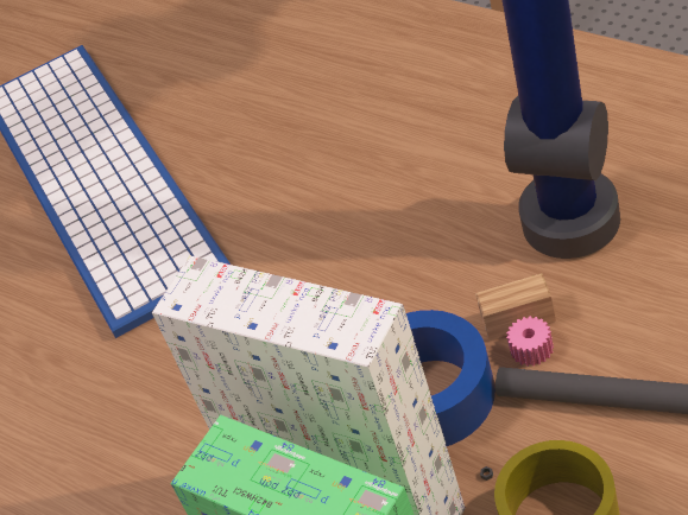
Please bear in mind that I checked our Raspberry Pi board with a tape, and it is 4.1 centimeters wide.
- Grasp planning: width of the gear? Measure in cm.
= 3.7
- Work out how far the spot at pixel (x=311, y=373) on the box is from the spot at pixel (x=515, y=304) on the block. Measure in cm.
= 31.4
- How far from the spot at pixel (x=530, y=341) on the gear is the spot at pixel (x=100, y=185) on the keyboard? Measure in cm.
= 51.3
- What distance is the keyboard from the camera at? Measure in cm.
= 158.6
